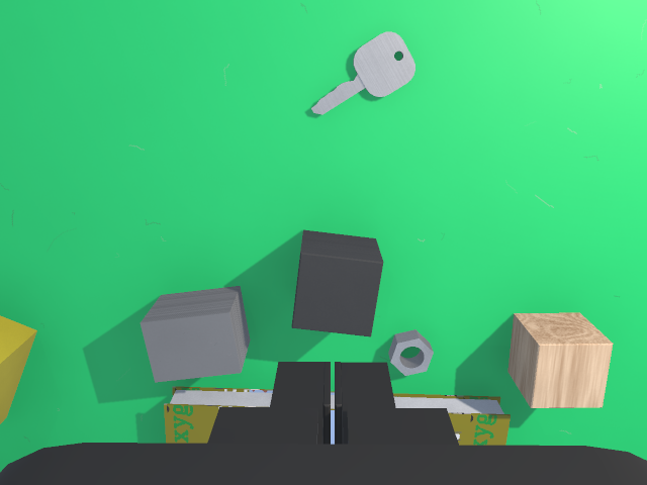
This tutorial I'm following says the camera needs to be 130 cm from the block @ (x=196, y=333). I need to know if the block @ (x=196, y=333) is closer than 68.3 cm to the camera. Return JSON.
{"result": true}

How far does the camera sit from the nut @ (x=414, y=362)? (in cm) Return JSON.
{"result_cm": 27.7}

